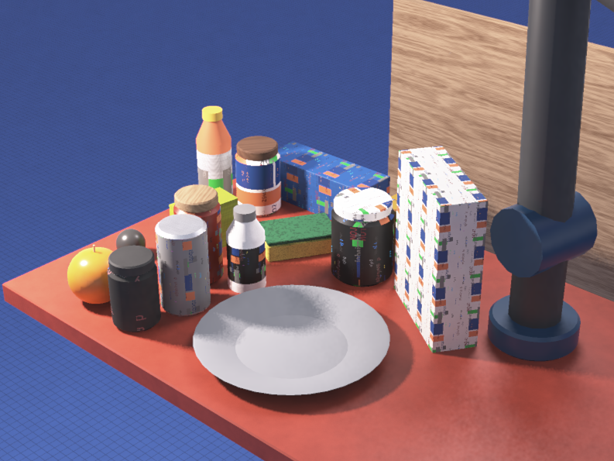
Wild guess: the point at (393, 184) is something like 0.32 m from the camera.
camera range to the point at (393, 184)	2.22 m
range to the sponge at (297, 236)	1.63 m
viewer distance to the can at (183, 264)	1.47 m
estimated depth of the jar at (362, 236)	1.53 m
